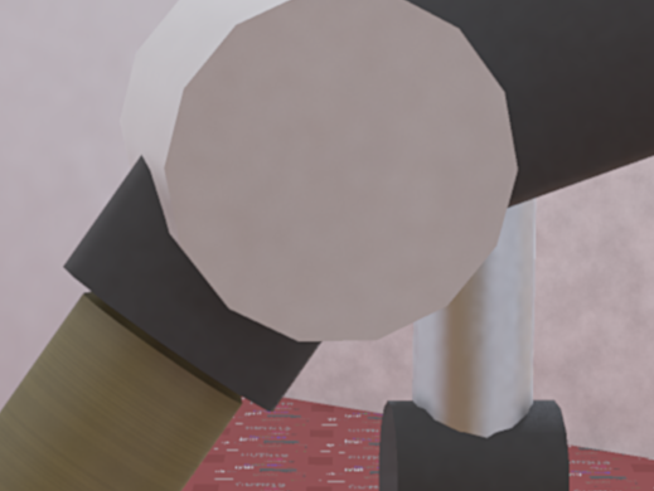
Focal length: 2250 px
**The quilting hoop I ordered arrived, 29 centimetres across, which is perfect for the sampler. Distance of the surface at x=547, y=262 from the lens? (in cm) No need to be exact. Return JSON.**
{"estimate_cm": 419}

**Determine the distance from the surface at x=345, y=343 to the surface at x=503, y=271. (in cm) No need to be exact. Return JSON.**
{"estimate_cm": 333}

